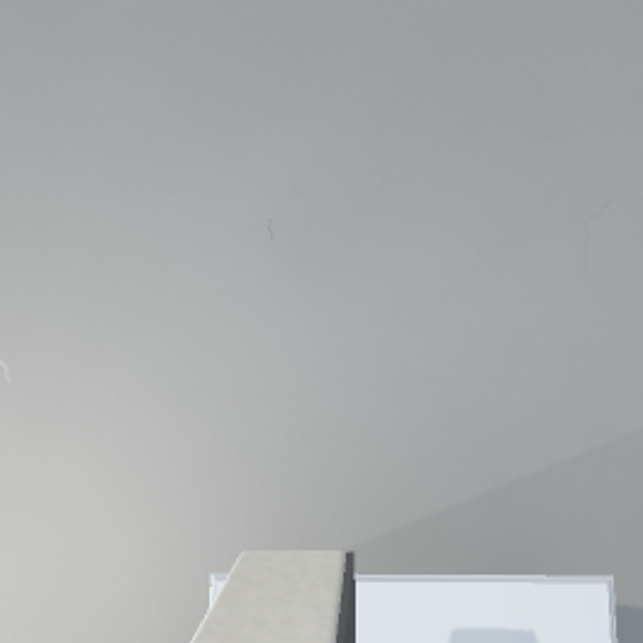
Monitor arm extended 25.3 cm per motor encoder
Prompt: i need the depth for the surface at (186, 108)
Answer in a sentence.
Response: The camera is separated from the surface at (186, 108) by 21.1 cm.

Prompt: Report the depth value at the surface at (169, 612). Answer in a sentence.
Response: The distance between the lens and the surface at (169, 612) is 18.8 cm.

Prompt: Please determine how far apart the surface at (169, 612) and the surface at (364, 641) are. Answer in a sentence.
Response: A straight line from the surface at (169, 612) to the surface at (364, 641) would be 4.9 cm long.

